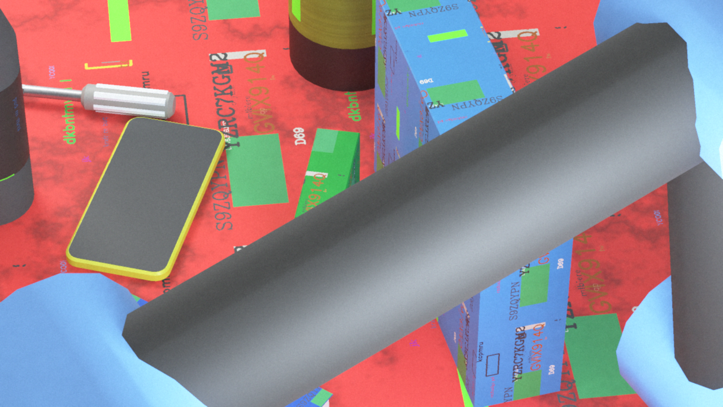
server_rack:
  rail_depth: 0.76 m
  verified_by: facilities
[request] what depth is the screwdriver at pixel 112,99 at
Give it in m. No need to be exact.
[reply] About 1.8 m
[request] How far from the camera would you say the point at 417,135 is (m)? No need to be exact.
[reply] About 1.63 m
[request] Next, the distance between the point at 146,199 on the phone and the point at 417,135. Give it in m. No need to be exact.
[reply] About 0.22 m
